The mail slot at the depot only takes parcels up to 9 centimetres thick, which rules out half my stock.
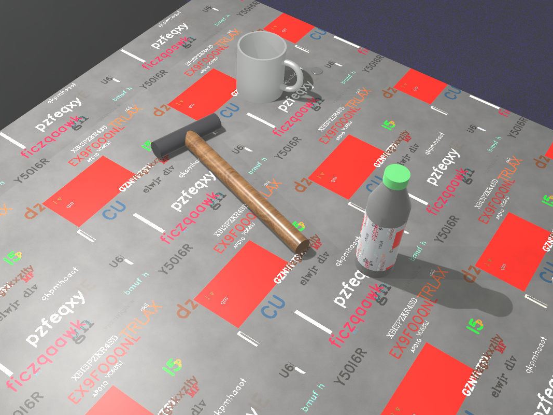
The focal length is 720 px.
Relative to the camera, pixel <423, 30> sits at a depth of 251 centimetres.
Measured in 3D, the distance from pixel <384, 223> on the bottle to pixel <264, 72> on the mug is 37 centimetres.
